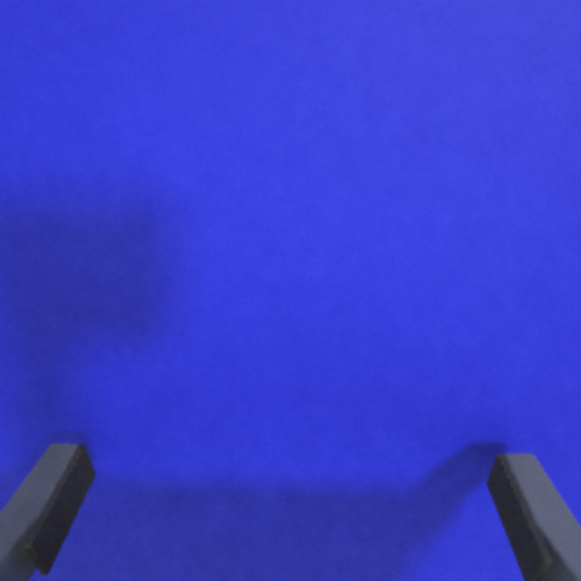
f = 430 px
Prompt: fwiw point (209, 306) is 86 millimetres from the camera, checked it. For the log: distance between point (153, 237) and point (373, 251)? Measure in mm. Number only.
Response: 40

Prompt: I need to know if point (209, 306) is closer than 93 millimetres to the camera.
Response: Yep.

